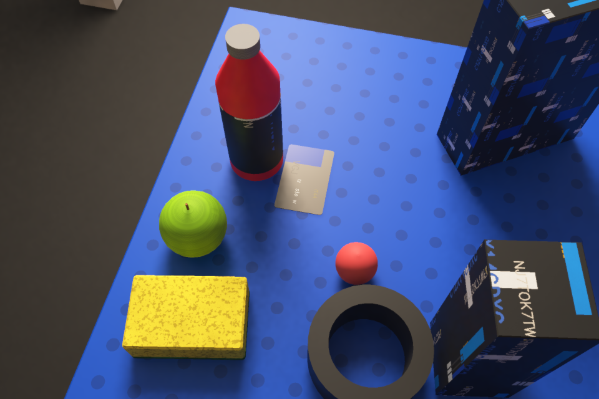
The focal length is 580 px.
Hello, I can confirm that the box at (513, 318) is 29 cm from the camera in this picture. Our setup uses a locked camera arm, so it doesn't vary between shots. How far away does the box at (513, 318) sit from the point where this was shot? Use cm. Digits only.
29
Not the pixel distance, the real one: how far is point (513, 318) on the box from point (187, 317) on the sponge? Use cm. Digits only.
23
